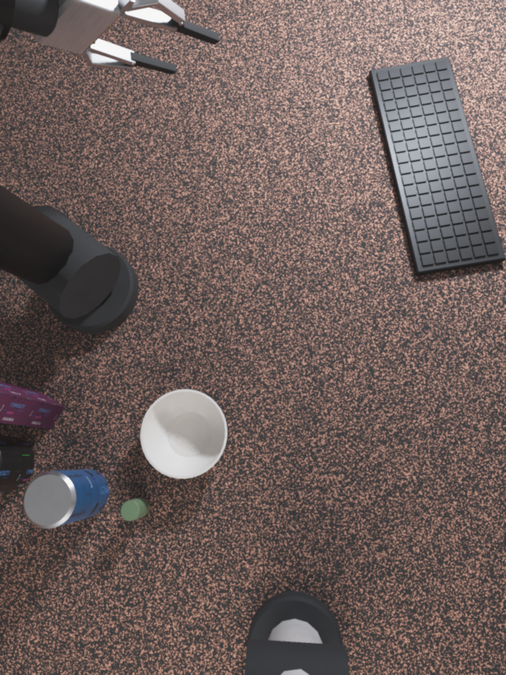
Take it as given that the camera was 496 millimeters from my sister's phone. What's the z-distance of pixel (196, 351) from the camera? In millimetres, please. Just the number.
760
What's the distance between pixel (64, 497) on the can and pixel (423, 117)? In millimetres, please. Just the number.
757
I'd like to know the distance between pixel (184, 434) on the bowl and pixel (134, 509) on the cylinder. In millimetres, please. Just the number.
120
